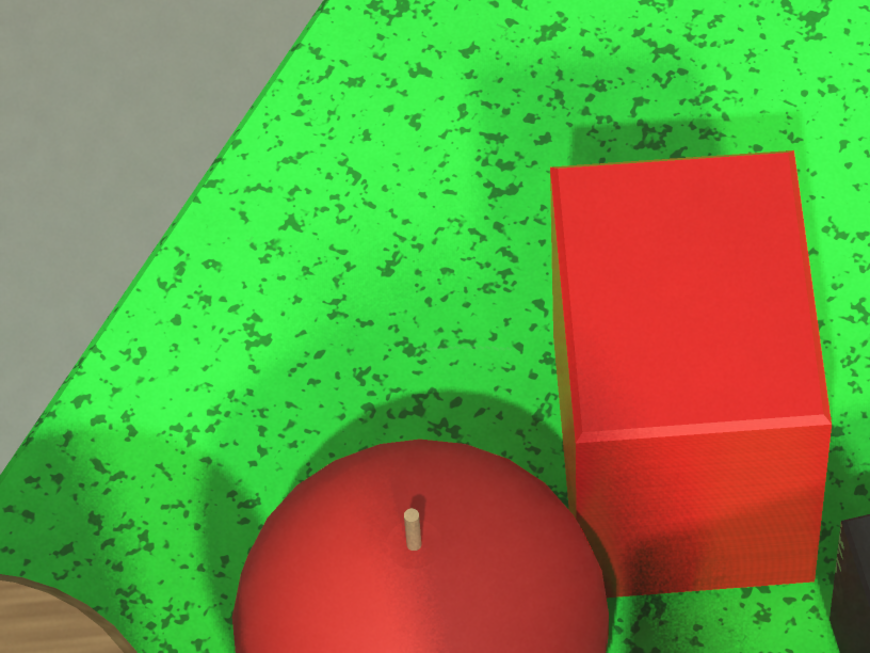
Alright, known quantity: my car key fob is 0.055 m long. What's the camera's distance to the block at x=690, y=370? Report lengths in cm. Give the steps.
Actual size ≈ 8.1 cm
Edge pixels: (675, 158), (708, 589)
Size in pixels = √((708 − 675)² + (589 − 158)²) = 432 px
Focal length ≈ 3580 px
Distance = focal length × actual size ÷ size in pixels = 3580 × 8.1 ÷ 432 = 67.1 cm
